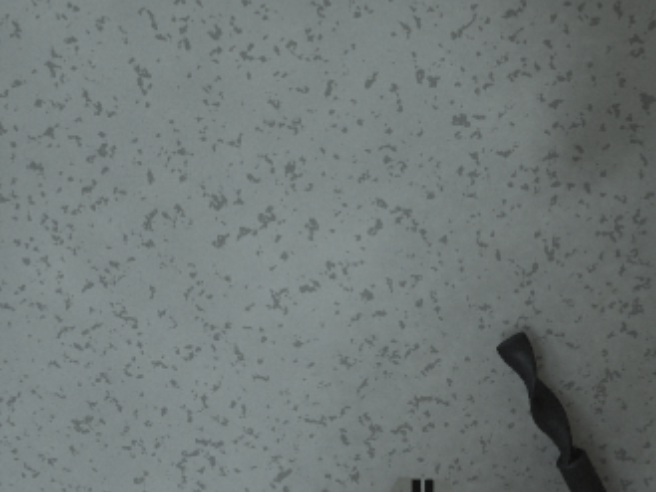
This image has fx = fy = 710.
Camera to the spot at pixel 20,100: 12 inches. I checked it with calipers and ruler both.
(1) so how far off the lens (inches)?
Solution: 12 inches
